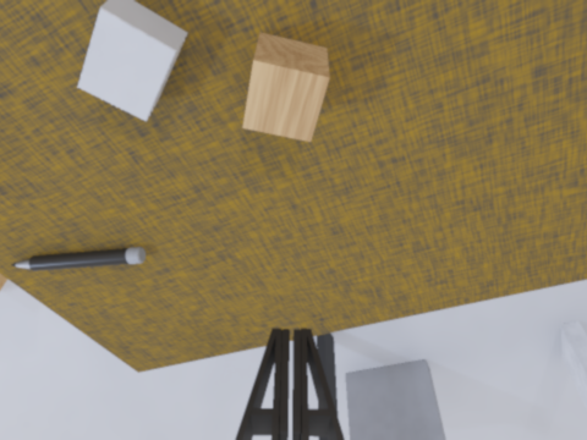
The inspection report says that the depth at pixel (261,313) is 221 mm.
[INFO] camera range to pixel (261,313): 221 mm
